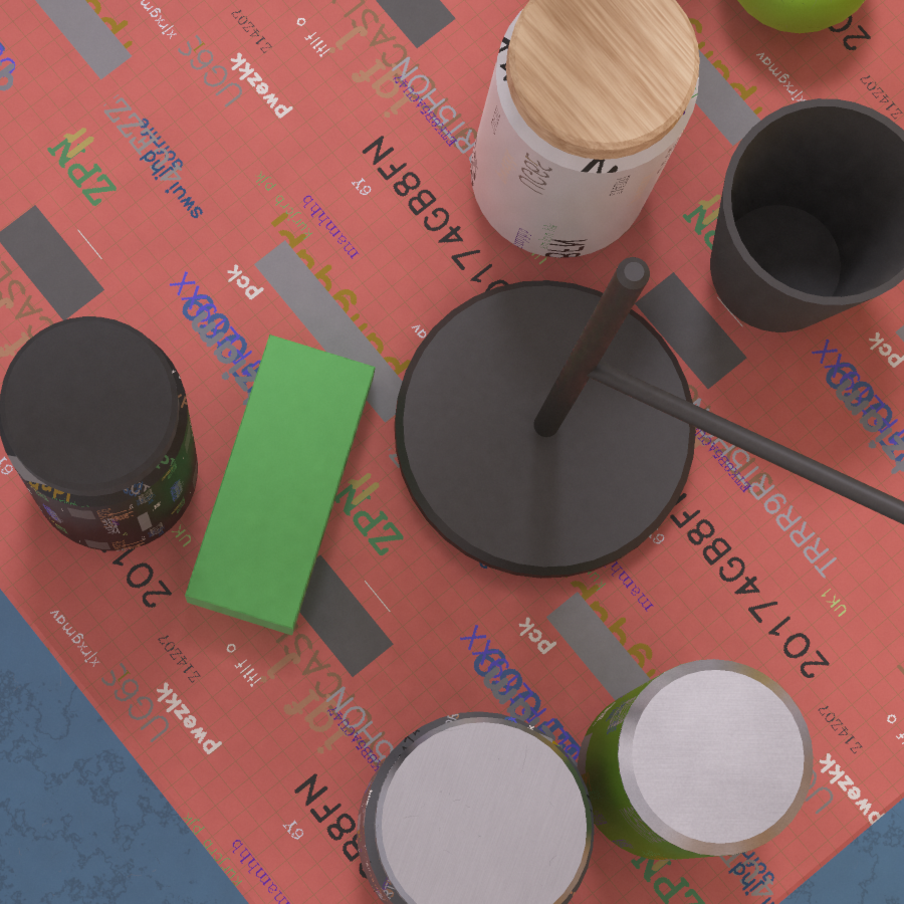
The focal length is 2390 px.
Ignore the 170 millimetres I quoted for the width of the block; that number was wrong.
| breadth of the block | 43 millimetres |
